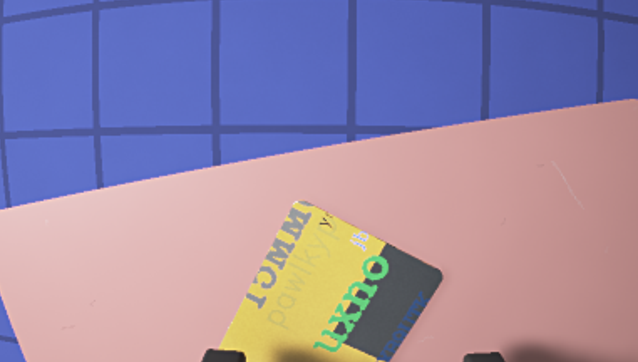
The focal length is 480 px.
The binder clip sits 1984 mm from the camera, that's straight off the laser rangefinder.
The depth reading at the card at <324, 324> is 155 mm.
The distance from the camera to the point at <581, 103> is 140 mm.
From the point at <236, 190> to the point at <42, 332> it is 101 mm.
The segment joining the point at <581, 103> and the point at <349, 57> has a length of 77 mm.
